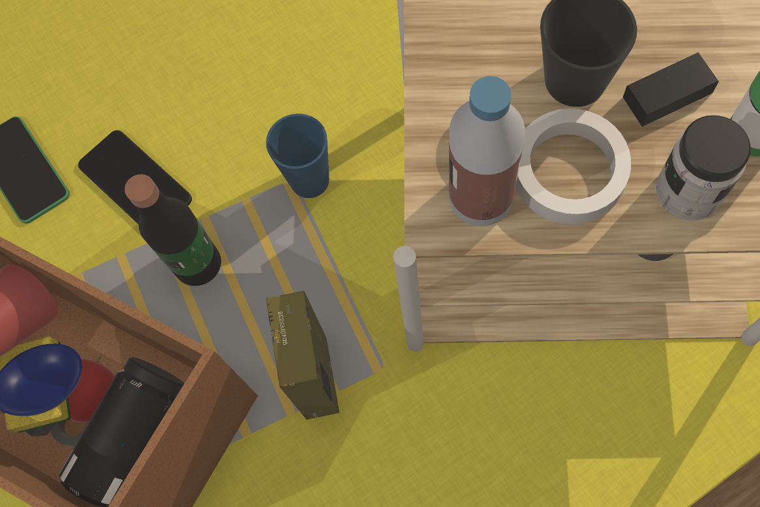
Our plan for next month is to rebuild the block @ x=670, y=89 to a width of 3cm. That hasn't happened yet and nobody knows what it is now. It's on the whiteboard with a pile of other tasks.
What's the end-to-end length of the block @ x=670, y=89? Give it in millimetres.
82 millimetres.
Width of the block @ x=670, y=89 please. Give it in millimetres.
40 millimetres.
